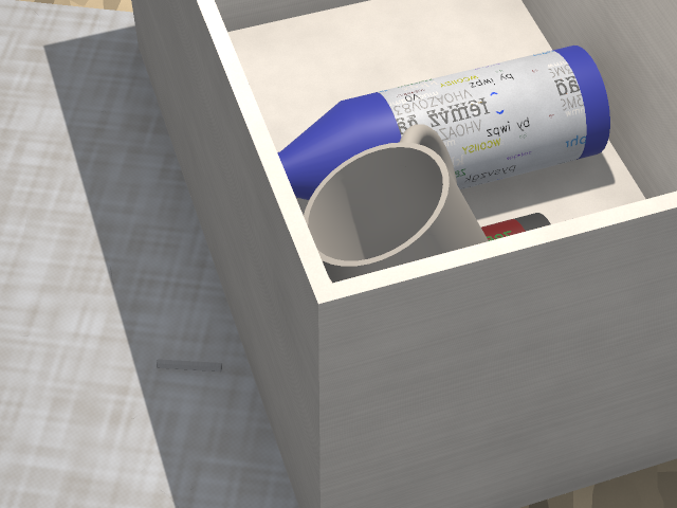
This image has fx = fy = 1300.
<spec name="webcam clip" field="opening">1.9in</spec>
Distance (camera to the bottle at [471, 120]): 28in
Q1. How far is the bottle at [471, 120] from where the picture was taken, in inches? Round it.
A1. 28in

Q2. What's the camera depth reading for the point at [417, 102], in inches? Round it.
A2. 28in

